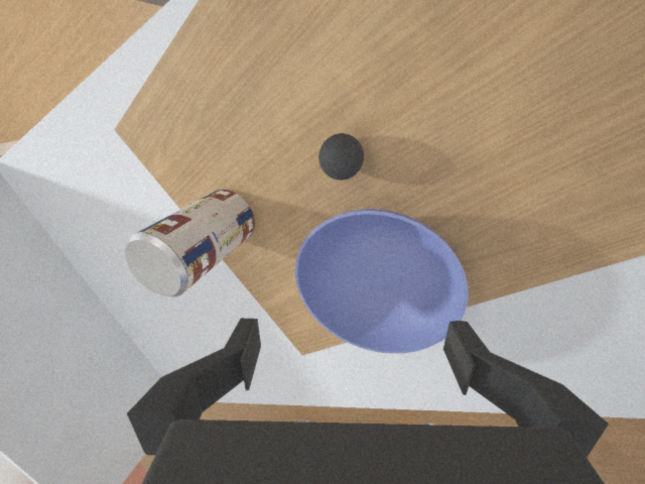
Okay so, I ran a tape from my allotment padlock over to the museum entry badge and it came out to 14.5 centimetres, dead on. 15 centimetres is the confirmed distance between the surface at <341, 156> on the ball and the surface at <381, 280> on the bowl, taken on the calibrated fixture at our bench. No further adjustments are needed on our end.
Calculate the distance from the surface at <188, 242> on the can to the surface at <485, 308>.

29.7 centimetres.

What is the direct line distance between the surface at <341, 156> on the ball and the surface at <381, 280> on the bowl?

15 centimetres.

